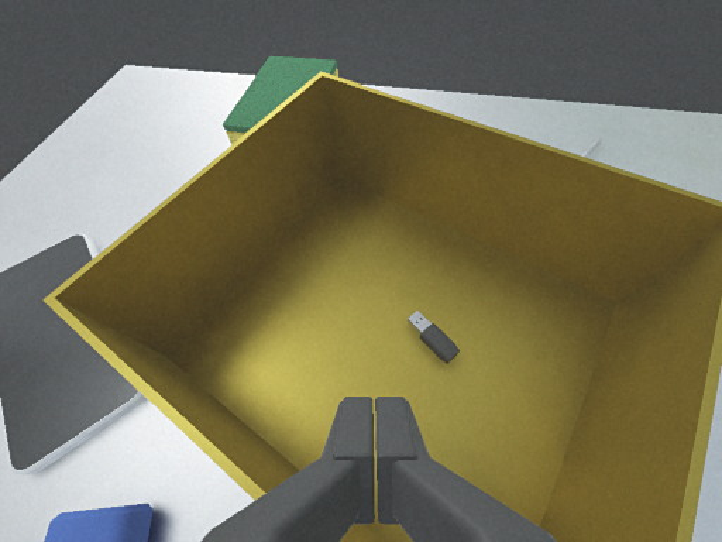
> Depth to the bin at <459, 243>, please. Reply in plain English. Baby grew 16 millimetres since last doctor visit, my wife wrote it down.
That's 239 millimetres.
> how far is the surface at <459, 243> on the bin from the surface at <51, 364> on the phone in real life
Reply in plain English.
Approximately 272 millimetres.
